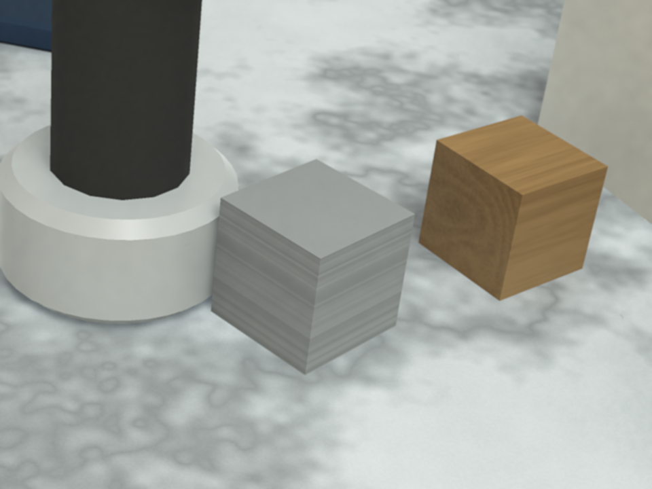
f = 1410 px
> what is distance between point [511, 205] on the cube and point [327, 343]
Straight line: 7.3 centimeters.
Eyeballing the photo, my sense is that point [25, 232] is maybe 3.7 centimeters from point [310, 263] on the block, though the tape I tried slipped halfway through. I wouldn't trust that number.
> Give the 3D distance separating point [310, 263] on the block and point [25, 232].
That's roughly 8.1 centimeters.
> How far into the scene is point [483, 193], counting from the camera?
It's about 42.9 centimeters away.
